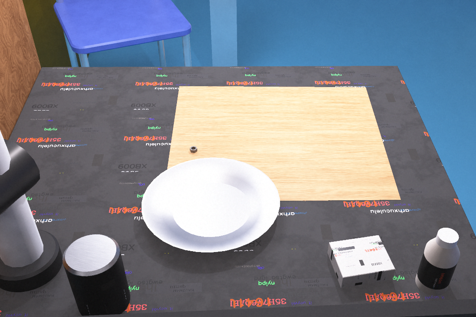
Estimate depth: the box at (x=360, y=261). 866mm
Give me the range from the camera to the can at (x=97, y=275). 727mm
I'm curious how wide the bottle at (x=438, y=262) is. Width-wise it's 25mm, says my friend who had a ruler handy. 25mm
